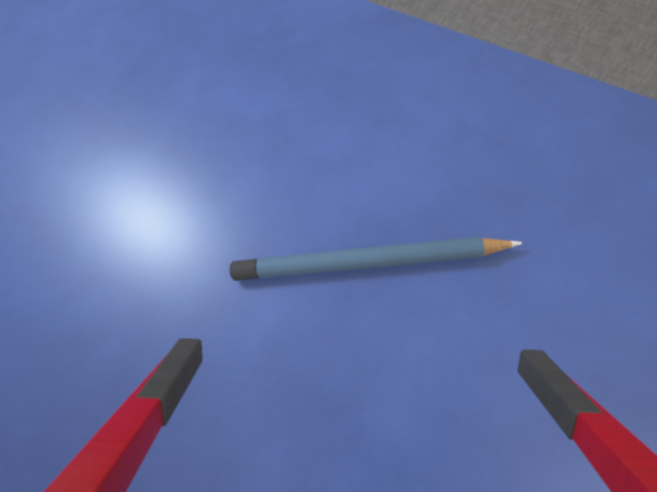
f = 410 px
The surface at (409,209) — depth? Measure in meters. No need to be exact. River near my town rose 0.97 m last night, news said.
0.22 m
